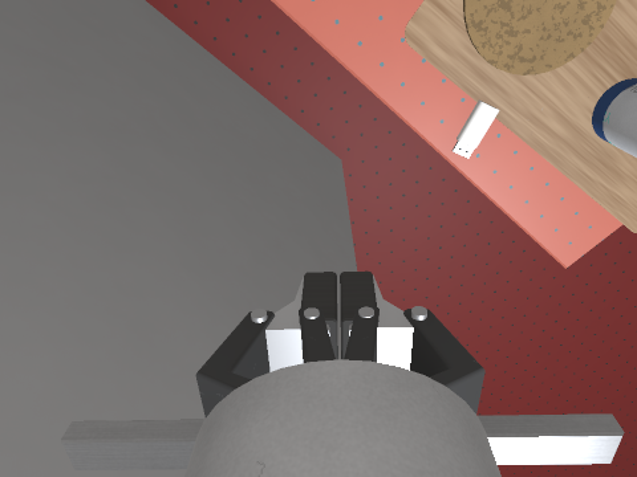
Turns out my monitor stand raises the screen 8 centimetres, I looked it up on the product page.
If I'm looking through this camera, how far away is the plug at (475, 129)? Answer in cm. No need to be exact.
Approximately 32 centimetres.
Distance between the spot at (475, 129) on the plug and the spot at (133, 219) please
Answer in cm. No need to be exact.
My estimate is 34 centimetres.
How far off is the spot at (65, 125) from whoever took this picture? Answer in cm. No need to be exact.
About 50 centimetres from the camera.
